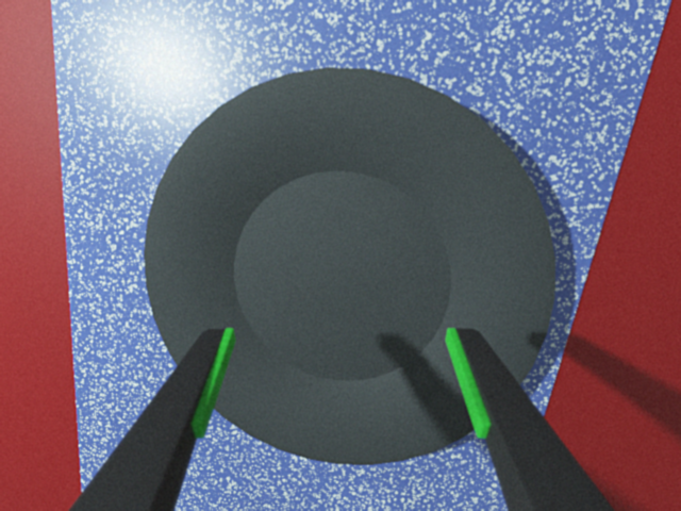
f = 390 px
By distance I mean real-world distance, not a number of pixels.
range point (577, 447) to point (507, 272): 0.1 m.
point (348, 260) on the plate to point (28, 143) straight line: 0.16 m.
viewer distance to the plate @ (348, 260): 0.17 m.
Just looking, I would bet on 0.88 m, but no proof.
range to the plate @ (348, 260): 0.17 m.
